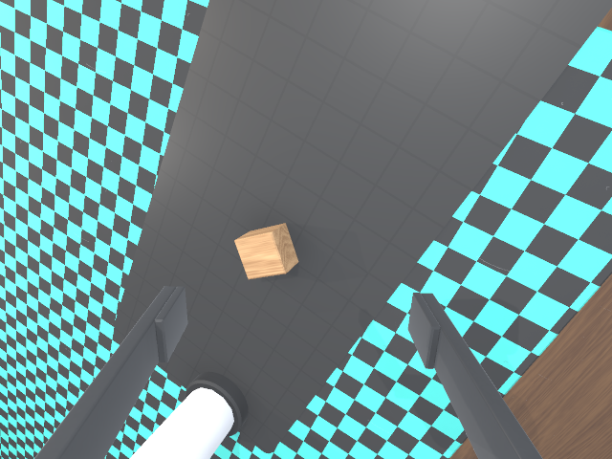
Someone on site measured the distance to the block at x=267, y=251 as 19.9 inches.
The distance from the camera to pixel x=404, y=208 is 18.2 inches.
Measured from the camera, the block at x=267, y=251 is 19.9 inches away.
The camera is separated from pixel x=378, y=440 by 23.3 inches.
